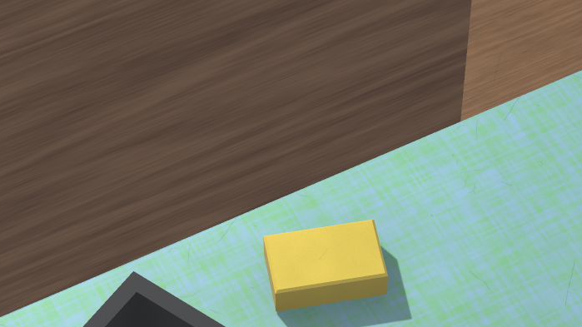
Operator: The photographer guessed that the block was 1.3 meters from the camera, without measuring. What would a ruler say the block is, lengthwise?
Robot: 0.058 meters
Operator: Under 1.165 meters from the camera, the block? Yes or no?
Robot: yes
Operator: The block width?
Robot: 0.039 meters
